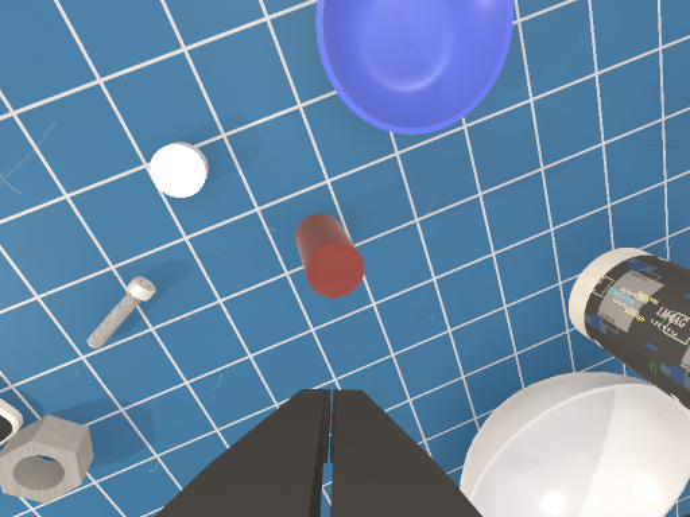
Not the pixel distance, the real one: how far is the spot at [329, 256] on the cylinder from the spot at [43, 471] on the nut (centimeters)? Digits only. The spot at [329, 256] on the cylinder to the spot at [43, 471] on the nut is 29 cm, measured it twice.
29
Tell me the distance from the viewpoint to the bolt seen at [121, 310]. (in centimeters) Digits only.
29.4
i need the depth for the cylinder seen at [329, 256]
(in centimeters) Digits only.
24.9
